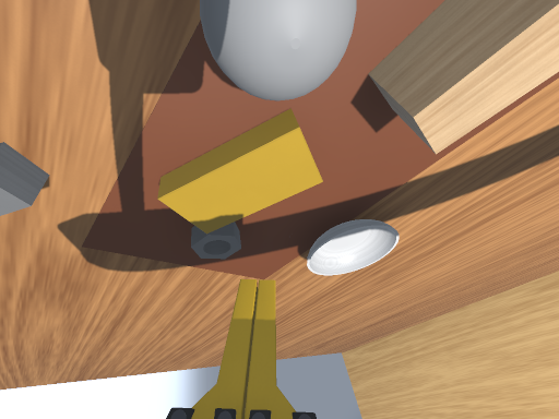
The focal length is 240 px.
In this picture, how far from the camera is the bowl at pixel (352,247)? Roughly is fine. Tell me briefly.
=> The bowl at pixel (352,247) sits about 30 cm away.
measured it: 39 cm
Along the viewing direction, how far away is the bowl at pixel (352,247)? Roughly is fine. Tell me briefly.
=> You said it's 39 cm.
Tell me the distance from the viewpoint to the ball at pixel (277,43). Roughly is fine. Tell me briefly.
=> That's 9 cm.
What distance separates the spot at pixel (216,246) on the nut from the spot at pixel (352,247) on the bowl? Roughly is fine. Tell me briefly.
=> Straight line: 21 cm.
